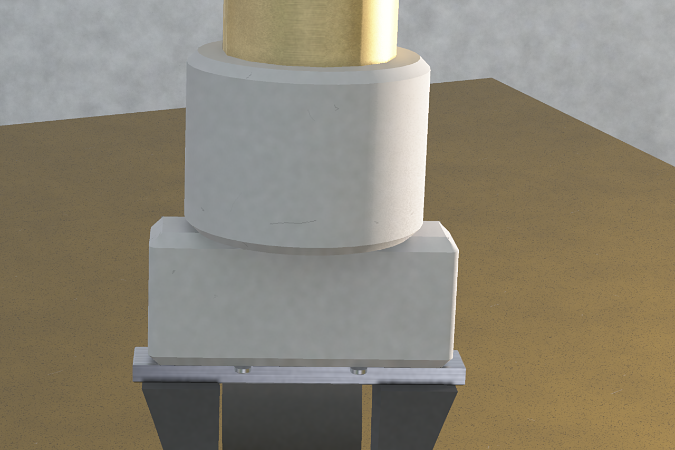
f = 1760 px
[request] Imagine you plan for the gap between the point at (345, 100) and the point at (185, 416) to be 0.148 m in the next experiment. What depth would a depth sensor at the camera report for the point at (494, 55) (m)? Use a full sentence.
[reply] The distance from the camera to the point at (494, 55) is 3.943 m.
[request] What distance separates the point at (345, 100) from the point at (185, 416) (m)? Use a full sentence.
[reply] The distance from the point at (345, 100) to the point at (185, 416) is 0.109 m.
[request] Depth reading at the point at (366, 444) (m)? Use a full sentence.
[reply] The point at (366, 444) is at a depth of 1.15 m.
